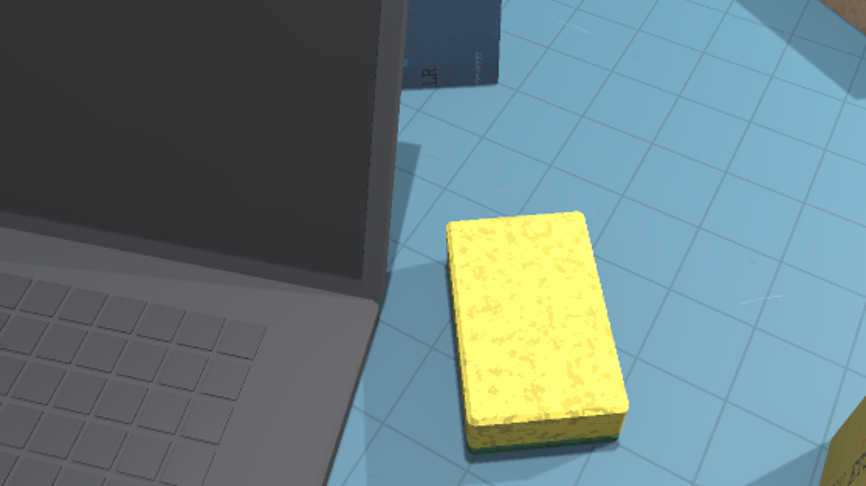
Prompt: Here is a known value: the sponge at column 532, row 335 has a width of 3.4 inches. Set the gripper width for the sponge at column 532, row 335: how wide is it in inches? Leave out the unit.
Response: 3.4

